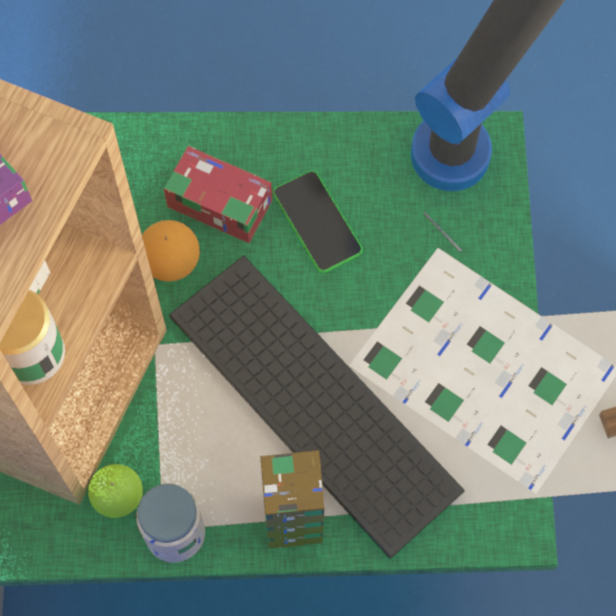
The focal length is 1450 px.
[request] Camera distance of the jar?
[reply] 1.7 m
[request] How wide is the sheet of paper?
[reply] 0.21 m
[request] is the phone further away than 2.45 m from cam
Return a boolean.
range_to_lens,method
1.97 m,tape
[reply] False
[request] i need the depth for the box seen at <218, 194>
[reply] 1.92 m
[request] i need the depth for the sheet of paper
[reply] 1.92 m
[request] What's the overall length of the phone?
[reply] 0.14 m
